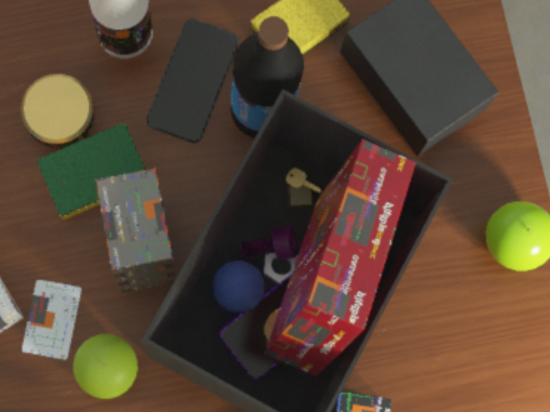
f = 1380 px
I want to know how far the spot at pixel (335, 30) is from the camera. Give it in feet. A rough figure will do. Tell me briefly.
6 feet, roughly.
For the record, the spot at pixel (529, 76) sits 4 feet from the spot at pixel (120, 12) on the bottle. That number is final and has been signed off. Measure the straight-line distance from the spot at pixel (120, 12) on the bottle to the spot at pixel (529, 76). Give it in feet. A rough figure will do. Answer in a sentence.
I get 4 feet.
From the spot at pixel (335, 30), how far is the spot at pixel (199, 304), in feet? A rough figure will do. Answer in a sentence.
I get 1 foot.
